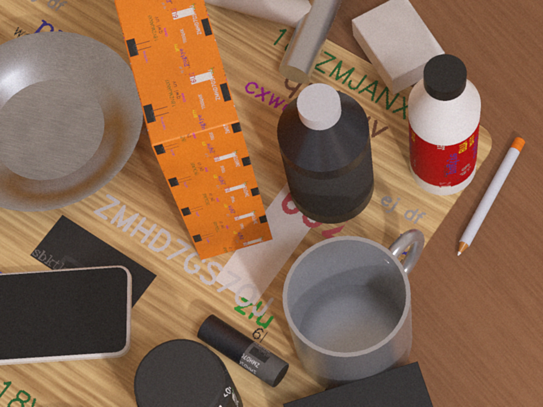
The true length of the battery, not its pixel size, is 73 millimetres.
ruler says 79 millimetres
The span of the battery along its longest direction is 79 millimetres.
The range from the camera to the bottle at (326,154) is 1031 millimetres.
